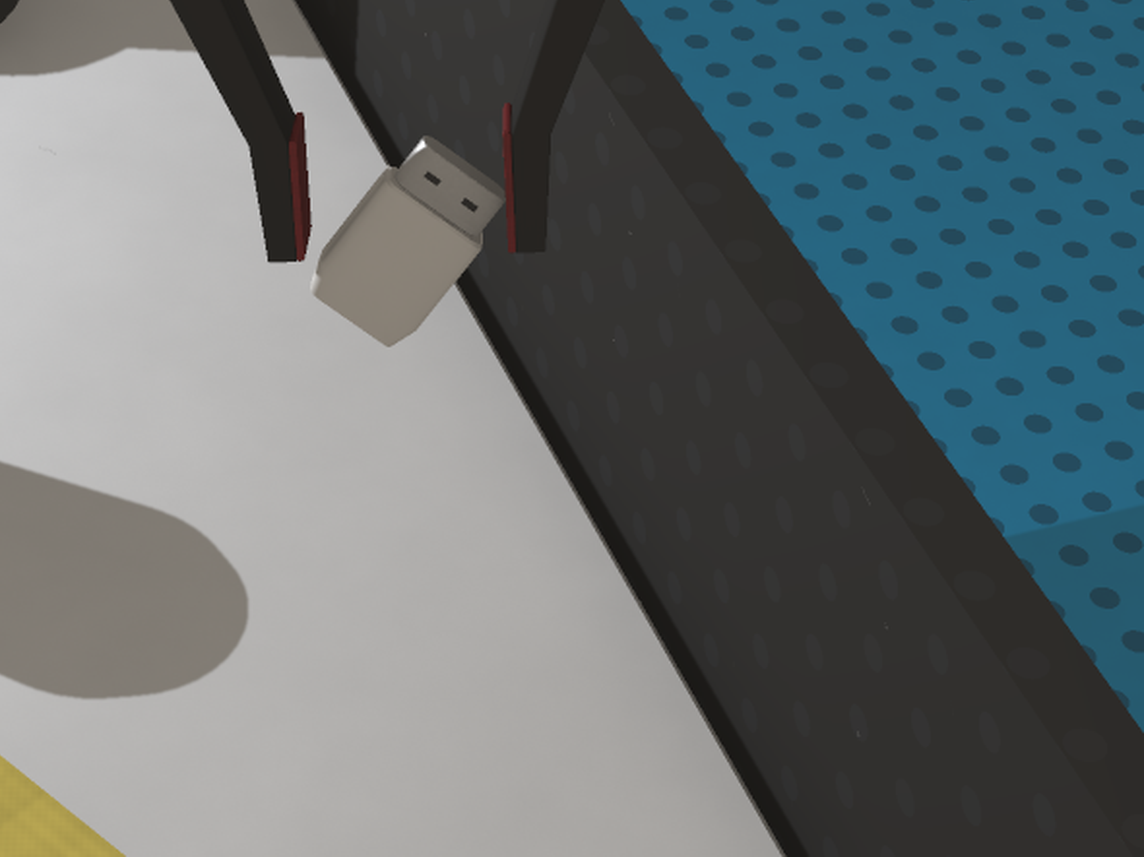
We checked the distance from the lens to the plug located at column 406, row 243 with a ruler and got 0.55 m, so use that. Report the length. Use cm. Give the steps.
Depth = 55.0 cm, as given
Opposite edges: (347, 319), (468, 163)
Size in the image = sqrt((468 - 347)^2 + (319 - 163)^2) = 197 px
Focal length ≈ 3040 px
Actual size = depth * size in the image / focal length = 55.0 * 197 / 3040 = 3.6 cm
